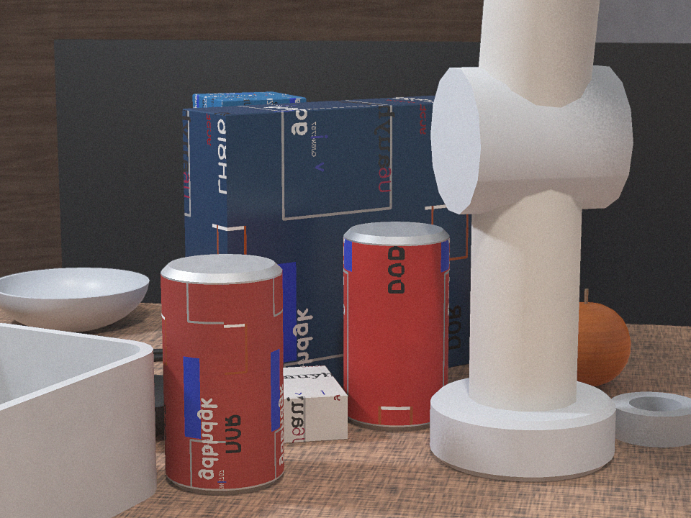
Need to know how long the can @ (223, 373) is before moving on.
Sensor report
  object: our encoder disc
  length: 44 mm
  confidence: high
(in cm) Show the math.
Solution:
Distance from the camera ≈ 79.8 cm
Opposite edges: (221, 254), (223, 494)
Size in pixels = √((223 - 221)² + (494 - 254)²) = 240 px
Focal length ≈ 1460 px
Real size = distance from the camera × size in pixels / focal length = 79.8 × 240 / 1460 = 13.1 cm
